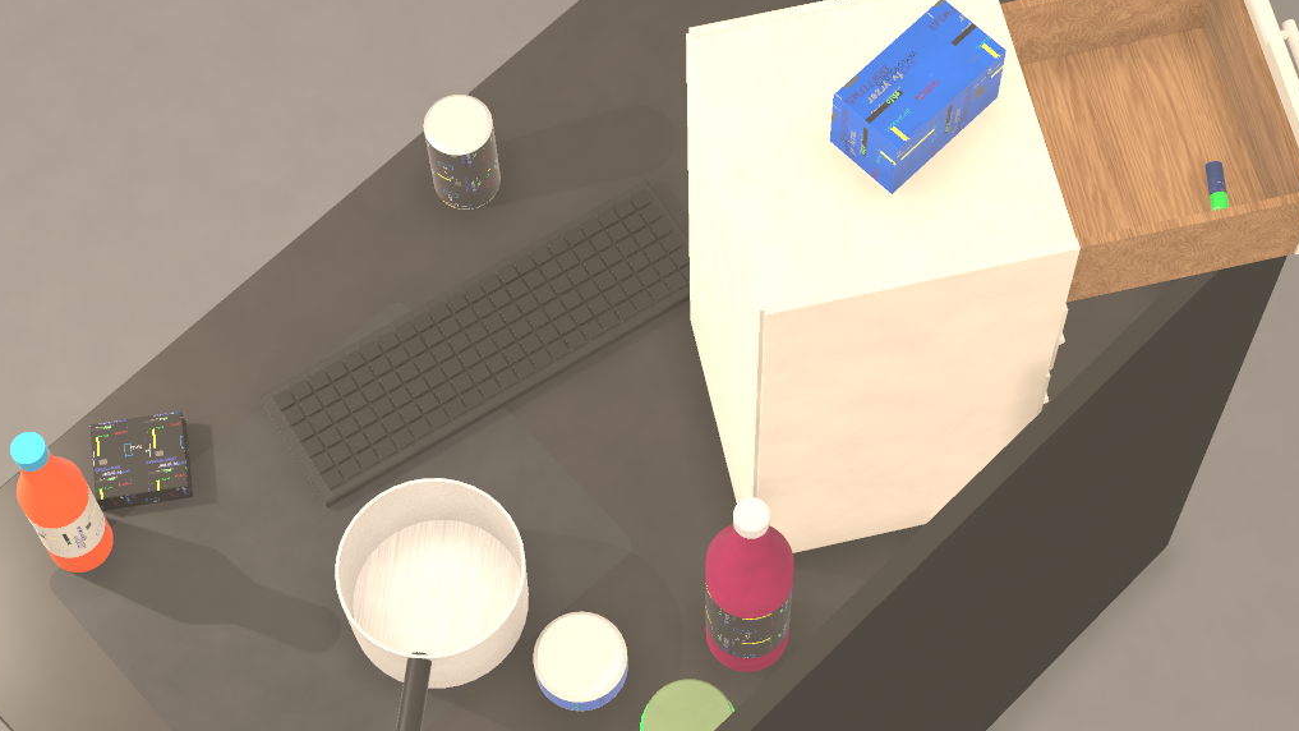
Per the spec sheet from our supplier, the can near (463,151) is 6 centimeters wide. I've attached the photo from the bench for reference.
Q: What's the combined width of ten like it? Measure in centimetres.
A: 60 centimeters
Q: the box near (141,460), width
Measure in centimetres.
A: about 8 centimeters
